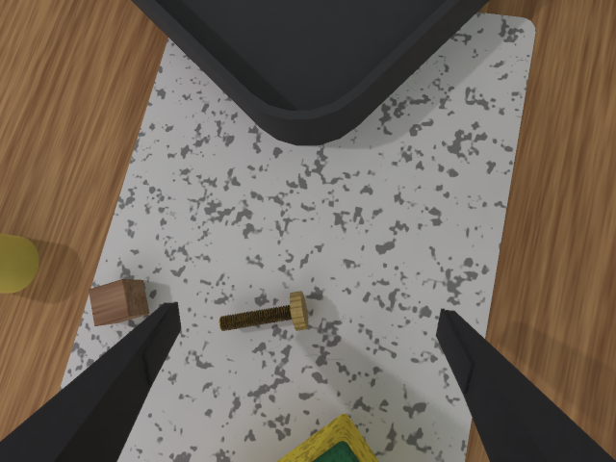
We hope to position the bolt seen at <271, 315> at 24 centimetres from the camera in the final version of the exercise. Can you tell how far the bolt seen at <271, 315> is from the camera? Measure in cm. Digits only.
18.4
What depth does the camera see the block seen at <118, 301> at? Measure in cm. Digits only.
18.7
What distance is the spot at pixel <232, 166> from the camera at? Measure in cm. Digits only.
21.3
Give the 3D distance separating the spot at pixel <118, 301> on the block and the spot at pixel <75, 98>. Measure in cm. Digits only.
13.9
